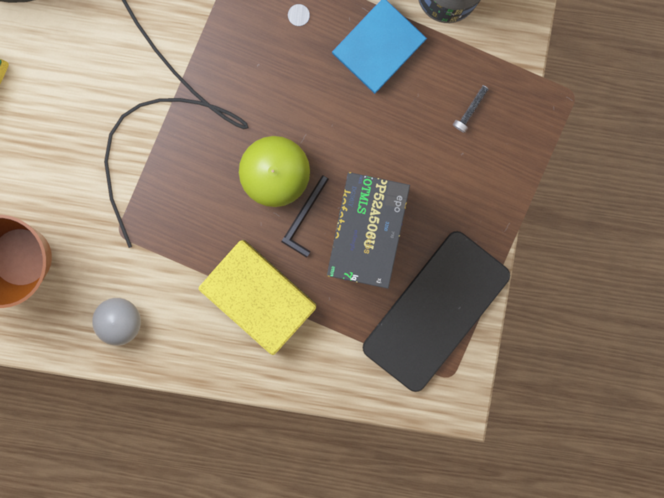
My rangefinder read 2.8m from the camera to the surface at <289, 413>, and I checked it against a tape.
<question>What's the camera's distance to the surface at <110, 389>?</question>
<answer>around 2.8m</answer>
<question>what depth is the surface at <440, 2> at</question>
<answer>around 1.75m</answer>
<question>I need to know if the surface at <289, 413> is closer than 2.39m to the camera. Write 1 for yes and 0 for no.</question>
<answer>0</answer>
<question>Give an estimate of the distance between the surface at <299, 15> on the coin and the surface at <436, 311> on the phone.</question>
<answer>around 0.41m</answer>
